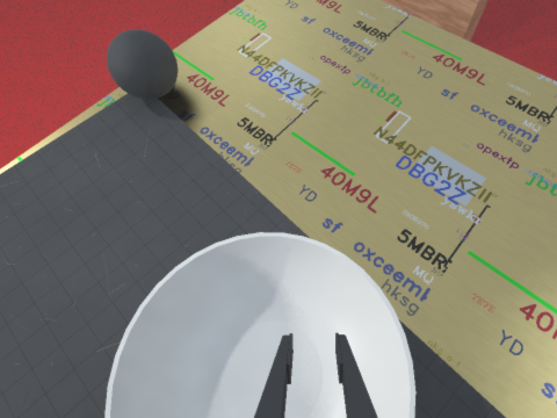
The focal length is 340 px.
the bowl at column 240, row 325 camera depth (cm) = 26.5
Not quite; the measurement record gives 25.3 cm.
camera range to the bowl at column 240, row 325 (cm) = 25.3
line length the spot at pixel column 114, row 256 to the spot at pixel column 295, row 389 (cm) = 18.1
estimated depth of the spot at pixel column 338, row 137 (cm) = 32.6
